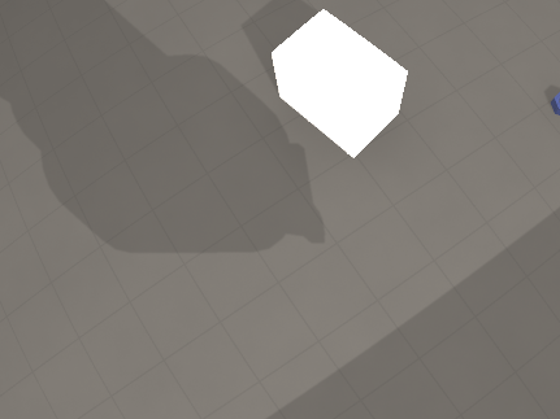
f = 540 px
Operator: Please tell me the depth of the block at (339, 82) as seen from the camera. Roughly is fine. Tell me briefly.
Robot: 10 in from the camera.
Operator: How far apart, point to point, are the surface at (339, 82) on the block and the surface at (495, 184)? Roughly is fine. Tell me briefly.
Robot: roughly 4 in
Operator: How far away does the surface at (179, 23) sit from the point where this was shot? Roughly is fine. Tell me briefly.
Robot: 12 in.
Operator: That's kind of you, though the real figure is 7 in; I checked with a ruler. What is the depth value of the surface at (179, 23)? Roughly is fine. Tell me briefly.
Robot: 7 in.
